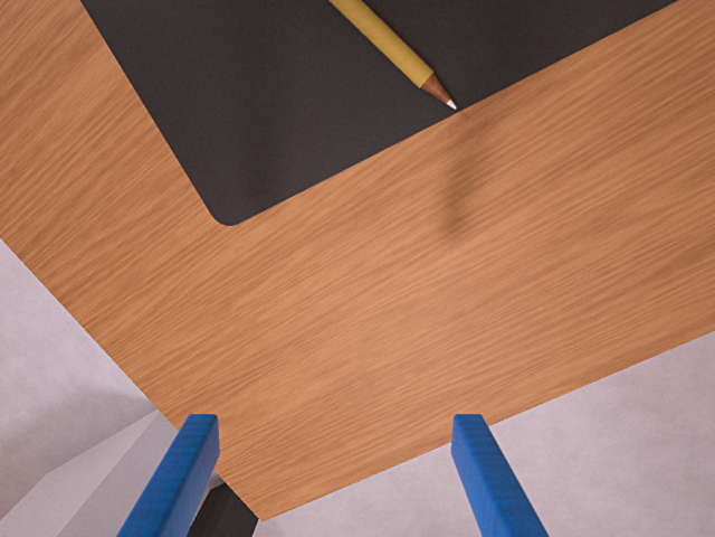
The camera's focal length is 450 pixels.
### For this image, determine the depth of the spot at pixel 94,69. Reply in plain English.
The spot at pixel 94,69 is at a depth of 208 mm.

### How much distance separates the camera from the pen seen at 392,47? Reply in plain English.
The distance between the lens and the pen seen at 392,47 is 180 mm.

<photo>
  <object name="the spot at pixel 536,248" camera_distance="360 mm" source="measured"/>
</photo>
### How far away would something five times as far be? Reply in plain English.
Going by the figure you gave, it's 1800 mm.

